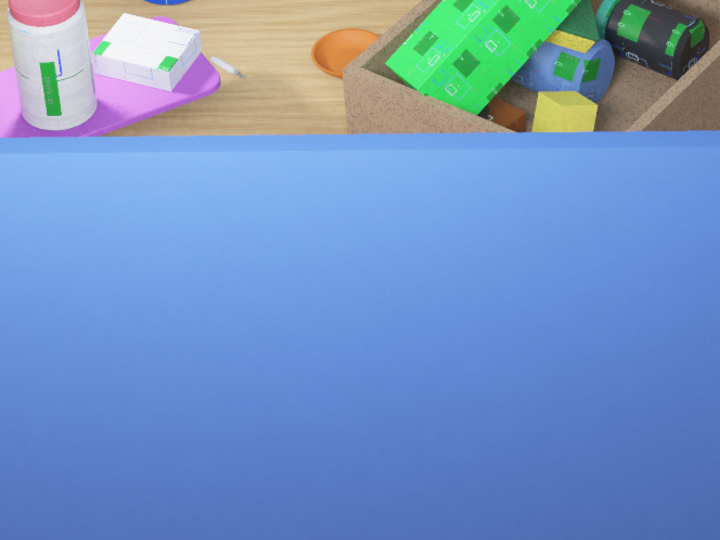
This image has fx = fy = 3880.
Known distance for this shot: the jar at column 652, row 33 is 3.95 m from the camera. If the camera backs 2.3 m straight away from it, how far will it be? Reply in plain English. That comes to 6.25 m.
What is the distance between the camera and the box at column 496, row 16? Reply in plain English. 3.79 m from the camera.
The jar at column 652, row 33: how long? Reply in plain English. It's 0.12 m long.
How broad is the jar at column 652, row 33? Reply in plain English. 0.07 m
